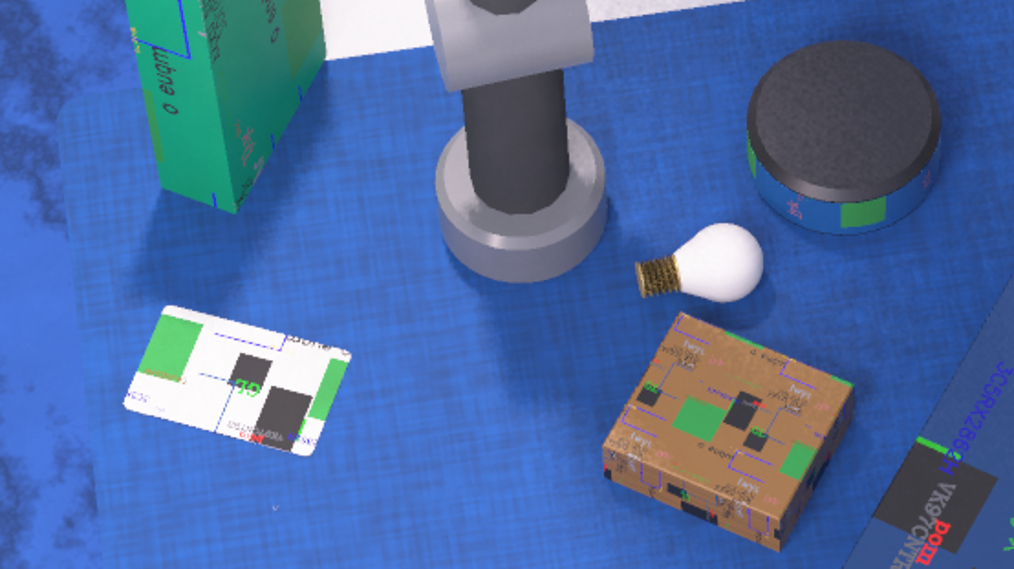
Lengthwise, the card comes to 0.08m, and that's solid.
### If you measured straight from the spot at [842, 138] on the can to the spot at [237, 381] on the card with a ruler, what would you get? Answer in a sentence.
From the spot at [842, 138] on the can to the spot at [237, 381] on the card it is 0.27m.

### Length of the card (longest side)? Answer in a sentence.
The overall length of the card works out to 0.08m.

